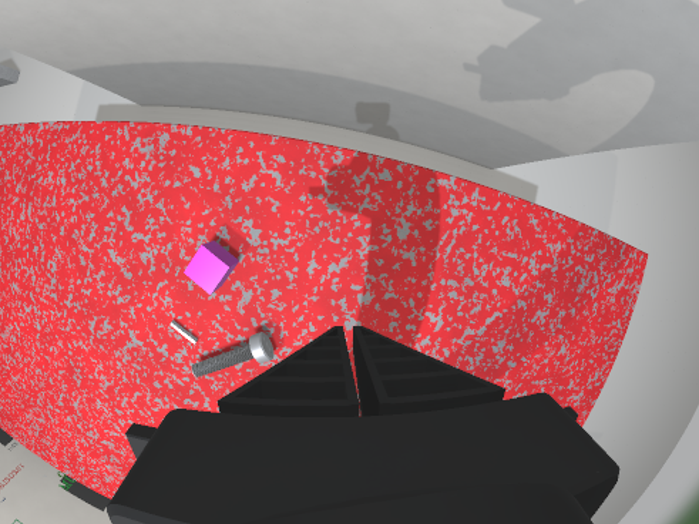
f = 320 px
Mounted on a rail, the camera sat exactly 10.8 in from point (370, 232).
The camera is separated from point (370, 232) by 10.8 in.
